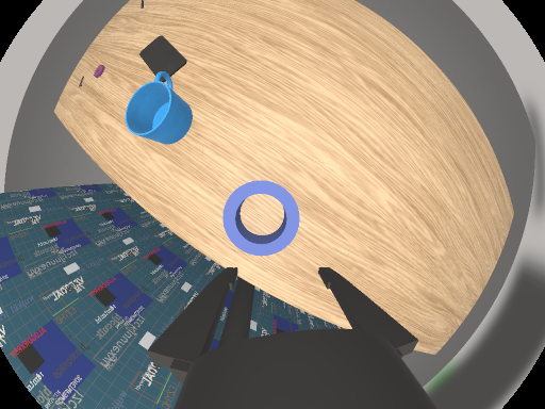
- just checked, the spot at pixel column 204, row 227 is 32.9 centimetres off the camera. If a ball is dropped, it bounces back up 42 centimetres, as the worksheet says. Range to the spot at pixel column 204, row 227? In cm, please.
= 32.9
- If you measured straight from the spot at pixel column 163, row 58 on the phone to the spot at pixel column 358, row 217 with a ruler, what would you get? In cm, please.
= 52.1
